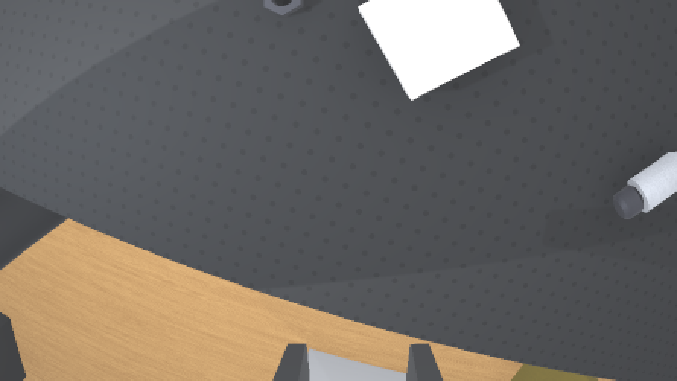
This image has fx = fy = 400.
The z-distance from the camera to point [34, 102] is 18.6 centimeters.
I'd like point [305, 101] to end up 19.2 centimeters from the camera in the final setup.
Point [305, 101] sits 18 centimeters from the camera.
